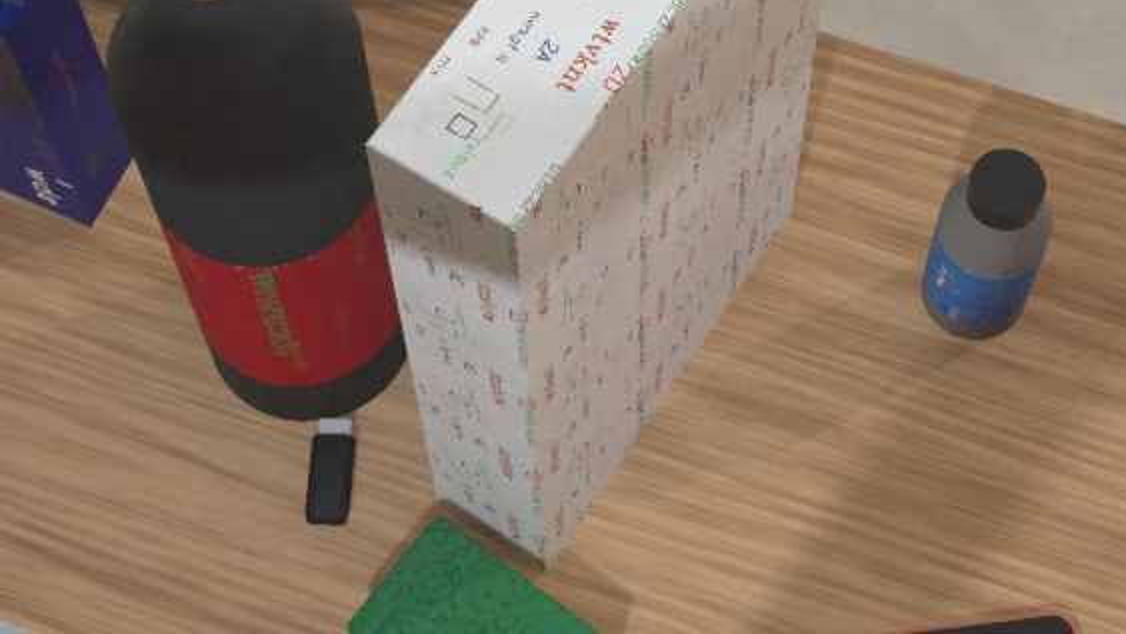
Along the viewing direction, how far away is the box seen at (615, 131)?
~738 mm.
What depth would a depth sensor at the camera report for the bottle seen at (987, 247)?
~963 mm.
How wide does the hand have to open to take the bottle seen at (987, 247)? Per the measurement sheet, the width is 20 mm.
20 mm.
